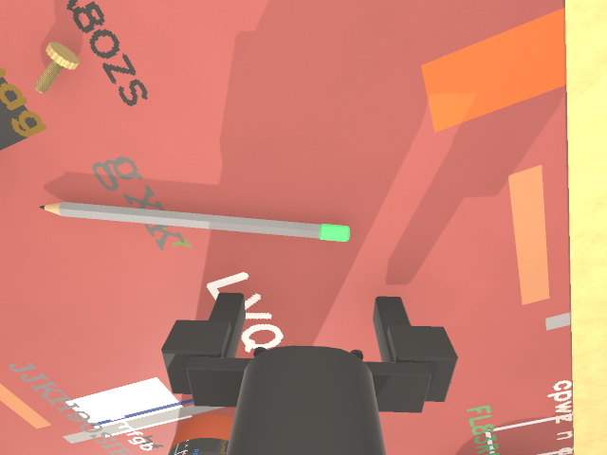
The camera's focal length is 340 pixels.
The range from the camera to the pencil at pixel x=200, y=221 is 150 mm.
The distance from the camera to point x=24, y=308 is 186 mm.
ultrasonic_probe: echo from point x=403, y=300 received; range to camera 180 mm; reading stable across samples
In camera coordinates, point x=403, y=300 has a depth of 180 mm.
